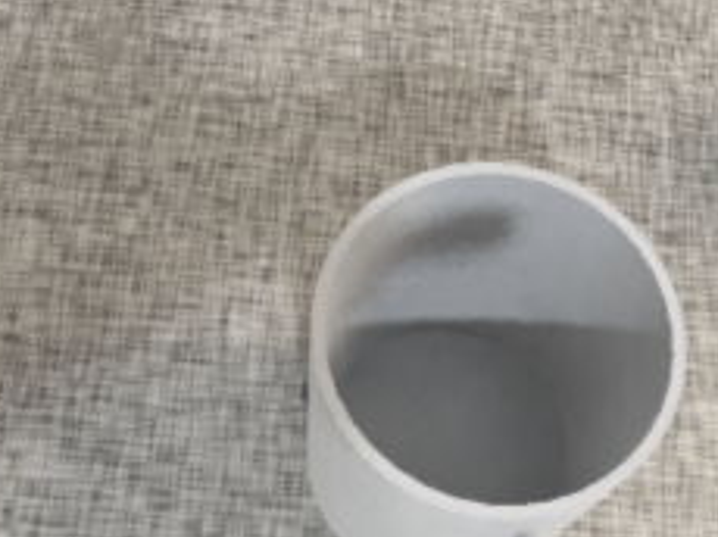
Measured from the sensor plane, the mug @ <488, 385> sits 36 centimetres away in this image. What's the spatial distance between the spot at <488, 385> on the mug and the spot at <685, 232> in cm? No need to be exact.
10 centimetres
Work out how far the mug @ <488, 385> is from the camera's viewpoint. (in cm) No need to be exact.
36 centimetres
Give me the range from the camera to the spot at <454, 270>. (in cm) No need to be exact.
32 centimetres
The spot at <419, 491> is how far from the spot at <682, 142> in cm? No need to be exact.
23 centimetres
